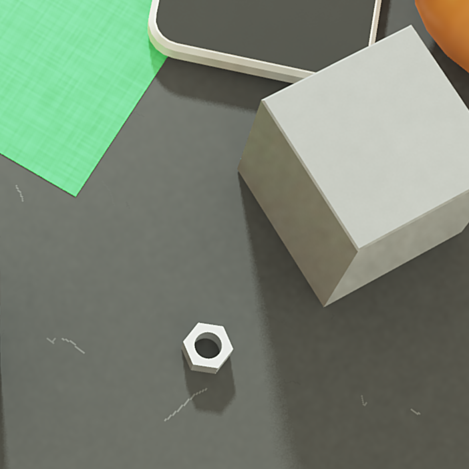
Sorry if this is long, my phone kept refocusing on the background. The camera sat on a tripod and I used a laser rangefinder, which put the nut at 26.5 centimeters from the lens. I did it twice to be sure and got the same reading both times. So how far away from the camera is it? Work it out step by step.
Depth ≈ 26.5 cm (your figure)
So the depth is 26.5 cm.
